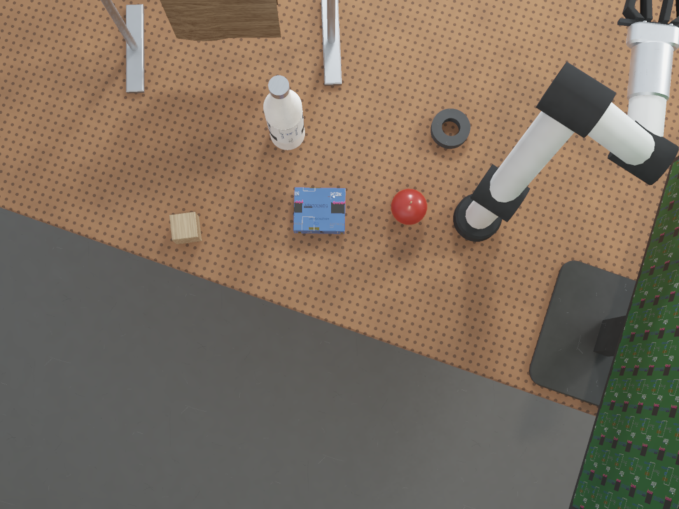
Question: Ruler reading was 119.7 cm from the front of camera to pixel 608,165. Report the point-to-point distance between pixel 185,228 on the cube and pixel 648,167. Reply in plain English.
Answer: Straight line: 62 cm.

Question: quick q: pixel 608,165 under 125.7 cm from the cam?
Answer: Yes.

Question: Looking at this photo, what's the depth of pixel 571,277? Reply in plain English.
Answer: It's 116.2 cm away.

